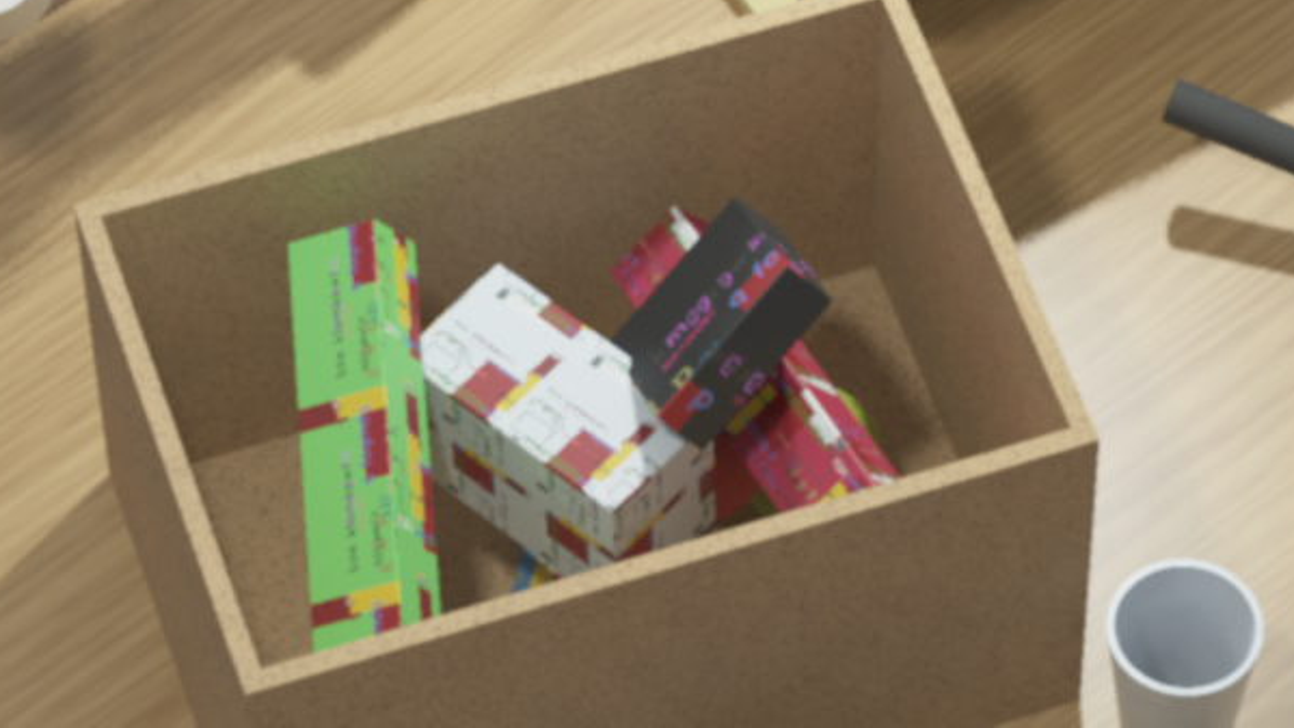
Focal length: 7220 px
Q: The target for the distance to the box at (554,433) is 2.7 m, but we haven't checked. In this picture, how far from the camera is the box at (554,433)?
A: 3.1 m
